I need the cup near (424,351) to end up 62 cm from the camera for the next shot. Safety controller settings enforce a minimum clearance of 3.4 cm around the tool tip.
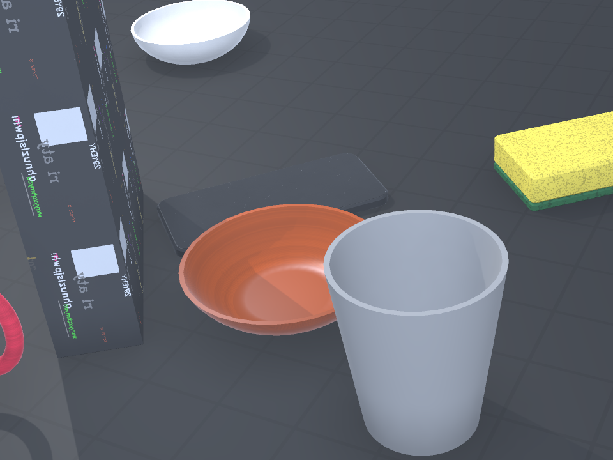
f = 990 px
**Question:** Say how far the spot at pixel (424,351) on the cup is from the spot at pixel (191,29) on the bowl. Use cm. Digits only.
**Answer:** 64

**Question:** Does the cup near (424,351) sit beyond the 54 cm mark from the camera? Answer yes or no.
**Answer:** no

